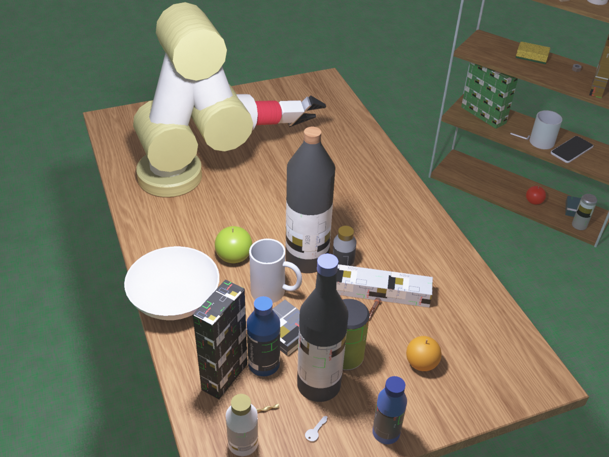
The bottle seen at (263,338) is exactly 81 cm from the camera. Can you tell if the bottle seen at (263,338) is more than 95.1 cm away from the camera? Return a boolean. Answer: false
